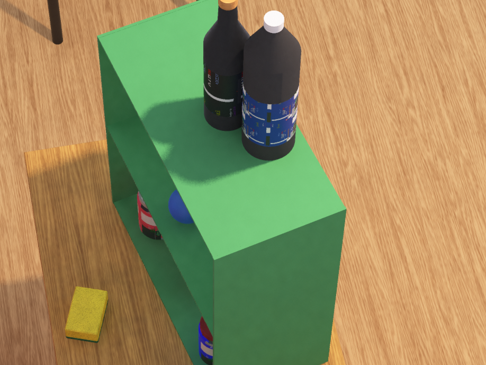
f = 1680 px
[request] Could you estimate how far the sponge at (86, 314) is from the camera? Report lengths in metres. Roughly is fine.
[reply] 3.1 m
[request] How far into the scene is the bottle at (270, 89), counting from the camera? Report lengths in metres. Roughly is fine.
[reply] 2.6 m
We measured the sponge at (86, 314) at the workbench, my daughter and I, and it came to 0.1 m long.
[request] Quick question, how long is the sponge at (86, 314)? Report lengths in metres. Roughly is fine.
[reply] 0.1 m
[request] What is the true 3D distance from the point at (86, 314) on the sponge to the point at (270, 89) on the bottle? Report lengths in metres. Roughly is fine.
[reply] 0.8 m
